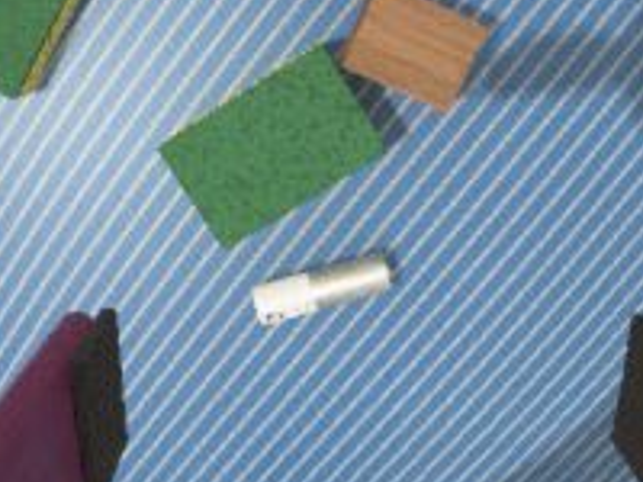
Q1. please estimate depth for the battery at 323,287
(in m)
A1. 0.407 metres

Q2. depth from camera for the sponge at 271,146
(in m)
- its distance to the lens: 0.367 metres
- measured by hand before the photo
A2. 0.367 metres

